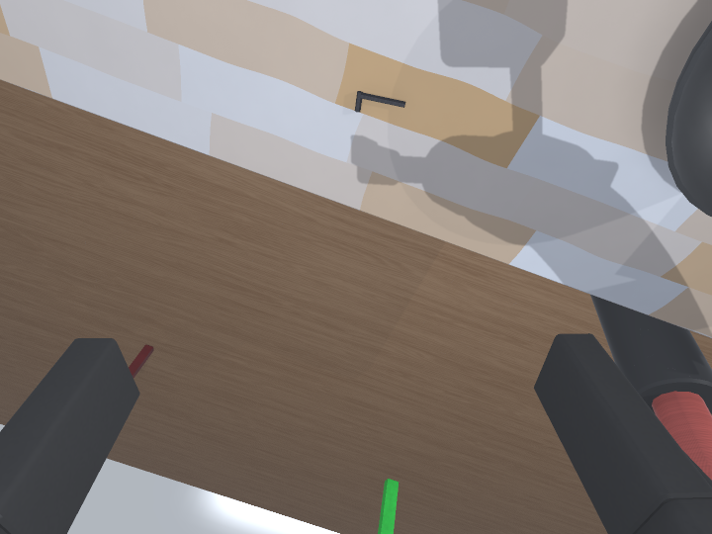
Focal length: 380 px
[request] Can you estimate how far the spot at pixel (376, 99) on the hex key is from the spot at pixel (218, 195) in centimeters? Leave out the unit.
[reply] 114.9
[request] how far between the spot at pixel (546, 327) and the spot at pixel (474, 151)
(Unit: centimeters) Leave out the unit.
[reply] 131.5
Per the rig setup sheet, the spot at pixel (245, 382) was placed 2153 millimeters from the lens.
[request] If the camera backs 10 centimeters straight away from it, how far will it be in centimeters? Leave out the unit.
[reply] 225.3
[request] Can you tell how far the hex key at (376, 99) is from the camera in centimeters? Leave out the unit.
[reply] 29.9
